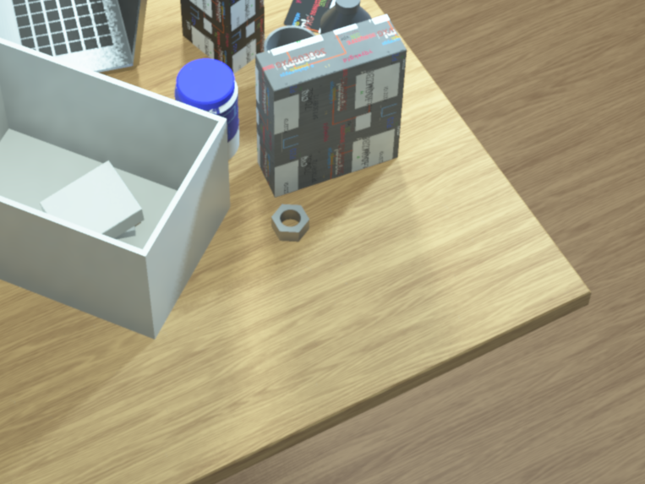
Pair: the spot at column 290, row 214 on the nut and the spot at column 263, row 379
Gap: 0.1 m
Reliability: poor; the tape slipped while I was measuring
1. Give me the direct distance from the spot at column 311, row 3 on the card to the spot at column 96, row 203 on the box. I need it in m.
0.47 m
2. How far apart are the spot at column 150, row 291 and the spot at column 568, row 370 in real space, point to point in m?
1.29 m
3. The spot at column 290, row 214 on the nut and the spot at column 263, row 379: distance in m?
0.22 m
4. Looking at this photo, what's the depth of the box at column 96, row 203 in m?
2.05 m
